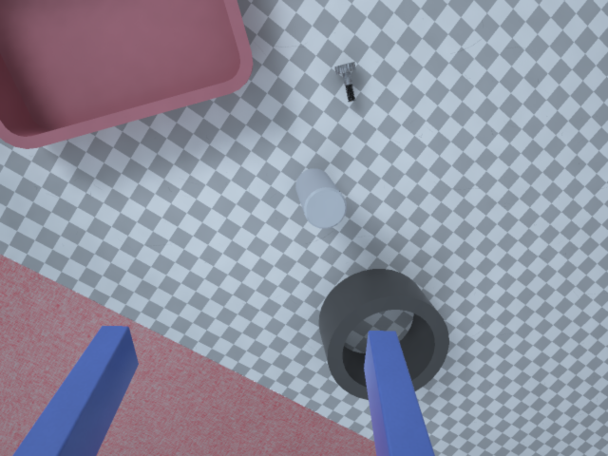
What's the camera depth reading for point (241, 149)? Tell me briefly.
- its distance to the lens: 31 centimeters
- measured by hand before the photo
Measured from the camera, point (241, 149) is 31 centimeters away.
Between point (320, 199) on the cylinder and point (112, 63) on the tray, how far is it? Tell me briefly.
Between point (112, 63) on the tray and point (320, 199) on the cylinder, the distance is 16.7 centimeters.
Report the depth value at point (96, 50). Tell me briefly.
The distance from the camera to point (96, 50) is 27.5 centimeters.
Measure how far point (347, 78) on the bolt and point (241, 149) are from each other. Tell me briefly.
As the crow flies, point (347, 78) on the bolt to point (241, 149) is 9.2 centimeters.
